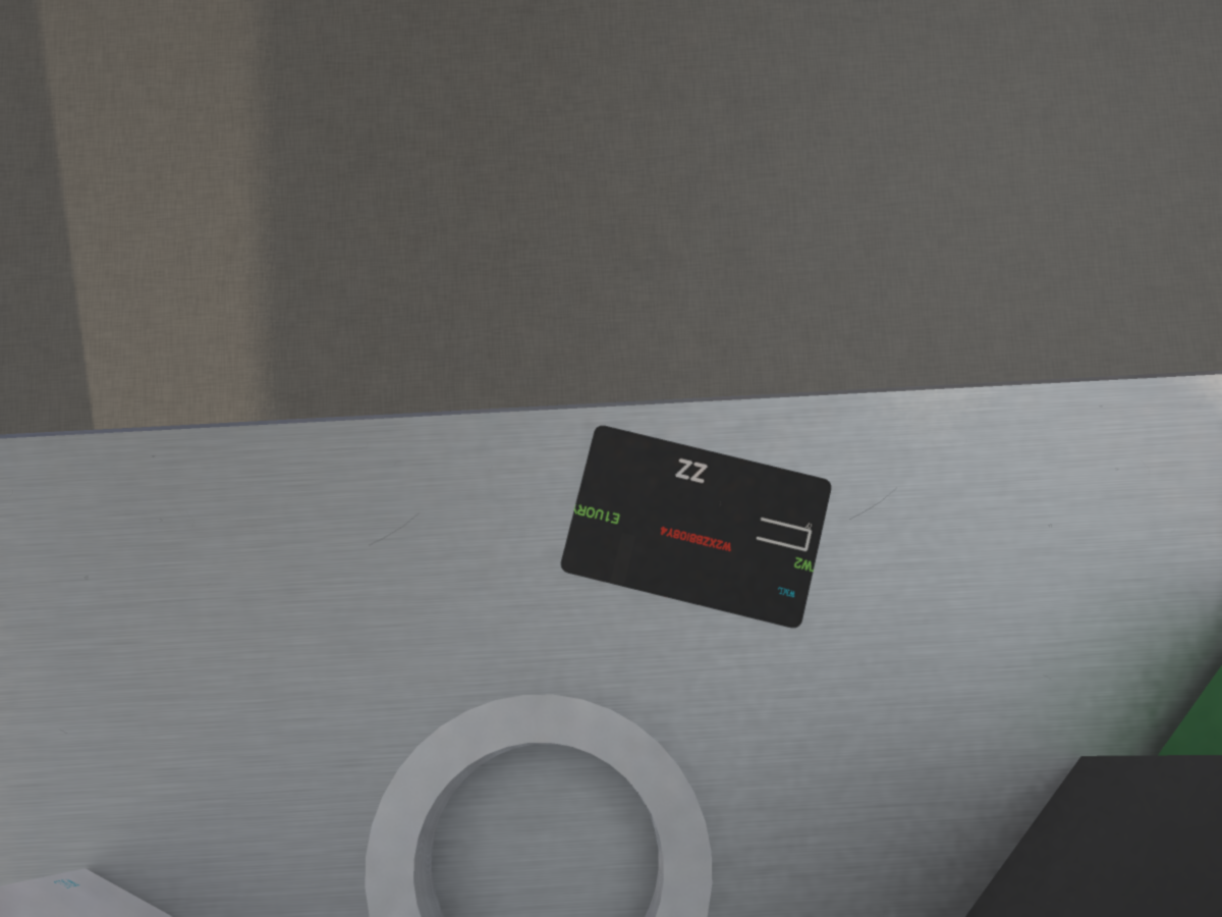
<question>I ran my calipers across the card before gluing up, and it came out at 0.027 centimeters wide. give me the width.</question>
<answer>About 5.4 centimeters, going by the photo. Is 0.027 centimeters a typo?</answer>
